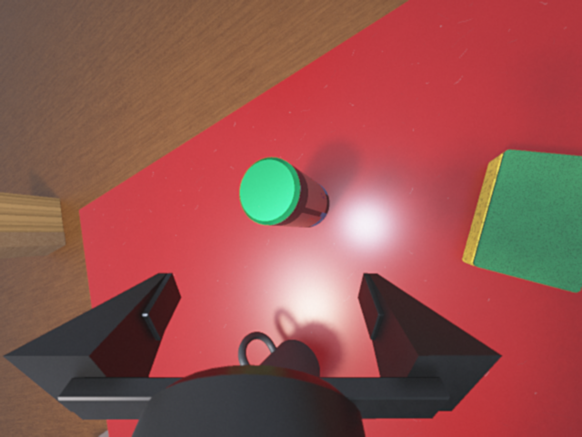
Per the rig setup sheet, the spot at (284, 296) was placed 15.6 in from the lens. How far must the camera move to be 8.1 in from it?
That would be 7.5 in.

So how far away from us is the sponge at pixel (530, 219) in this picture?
It's 9.5 in away.

